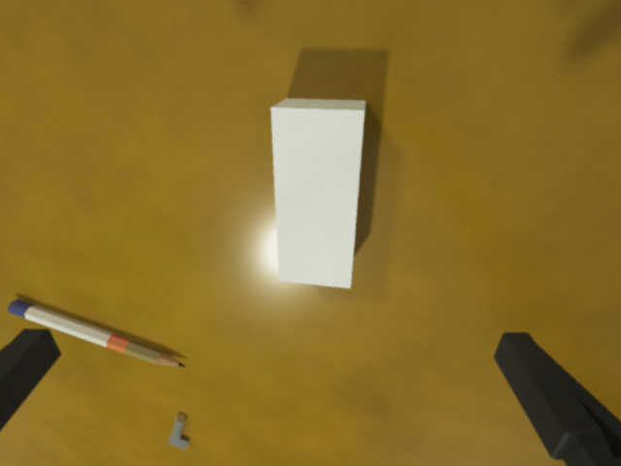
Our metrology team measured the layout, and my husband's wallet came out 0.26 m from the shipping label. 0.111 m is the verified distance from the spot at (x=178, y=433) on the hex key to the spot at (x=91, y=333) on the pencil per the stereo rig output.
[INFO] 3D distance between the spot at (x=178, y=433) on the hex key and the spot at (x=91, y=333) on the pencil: 0.111 m.
